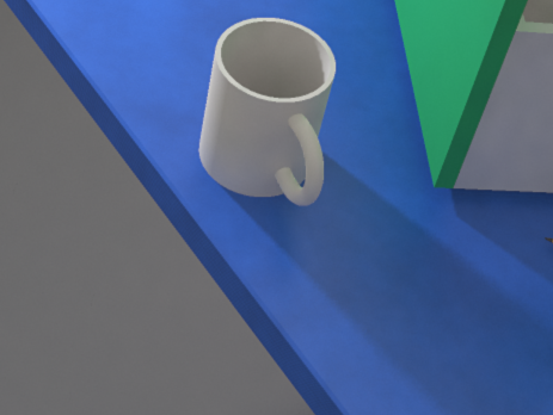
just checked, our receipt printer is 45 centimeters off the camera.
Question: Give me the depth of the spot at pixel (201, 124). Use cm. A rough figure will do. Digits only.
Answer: 80

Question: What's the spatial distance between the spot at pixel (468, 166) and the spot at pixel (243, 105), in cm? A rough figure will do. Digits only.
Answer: 15

